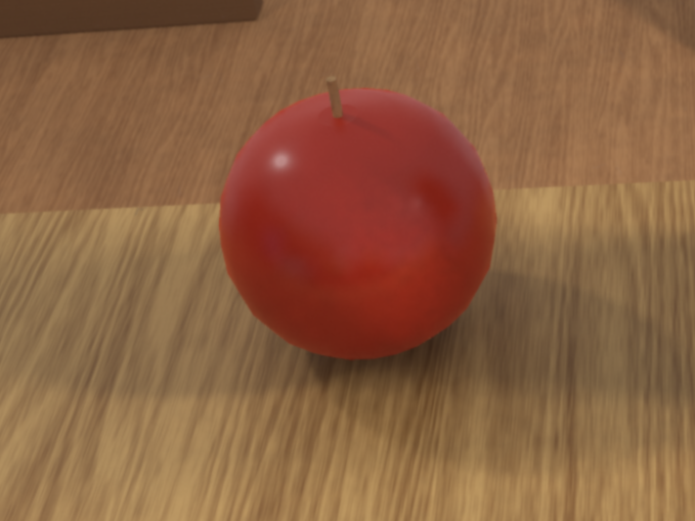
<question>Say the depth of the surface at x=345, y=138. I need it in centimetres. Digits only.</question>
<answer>42.1</answer>
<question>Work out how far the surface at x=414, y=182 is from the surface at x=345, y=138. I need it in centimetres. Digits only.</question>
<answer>2</answer>
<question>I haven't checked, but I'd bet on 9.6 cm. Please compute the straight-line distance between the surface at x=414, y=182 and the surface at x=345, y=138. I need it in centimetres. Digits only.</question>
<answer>2</answer>
